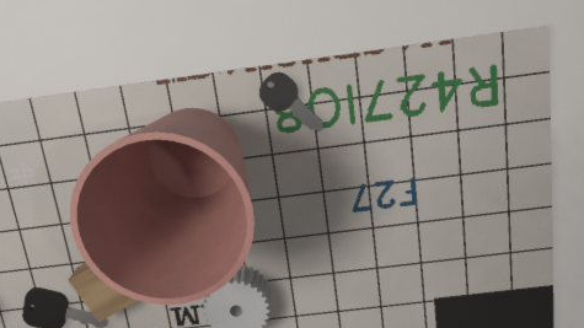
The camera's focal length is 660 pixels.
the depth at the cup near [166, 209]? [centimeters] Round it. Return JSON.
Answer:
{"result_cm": 35}
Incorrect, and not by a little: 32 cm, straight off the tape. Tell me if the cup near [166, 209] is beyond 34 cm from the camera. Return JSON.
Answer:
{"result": false}
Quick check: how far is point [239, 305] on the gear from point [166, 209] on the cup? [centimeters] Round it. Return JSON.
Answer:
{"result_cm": 6}
